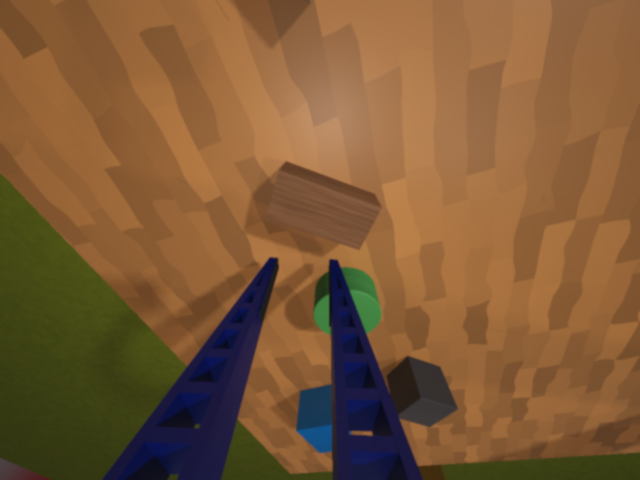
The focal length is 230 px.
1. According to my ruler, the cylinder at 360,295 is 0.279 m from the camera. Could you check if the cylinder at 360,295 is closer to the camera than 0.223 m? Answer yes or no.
No
